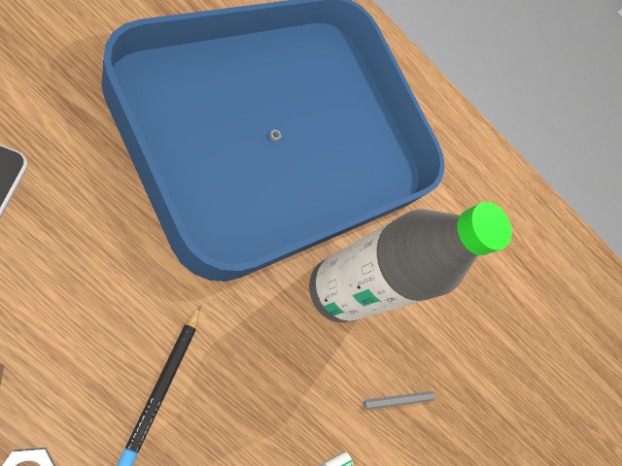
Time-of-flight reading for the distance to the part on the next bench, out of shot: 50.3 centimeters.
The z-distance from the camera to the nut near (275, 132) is 48.1 centimeters.
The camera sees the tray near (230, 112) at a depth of 47.1 centimeters.
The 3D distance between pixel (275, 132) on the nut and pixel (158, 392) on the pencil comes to 25.6 centimeters.
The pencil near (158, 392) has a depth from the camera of 36.8 centimeters.
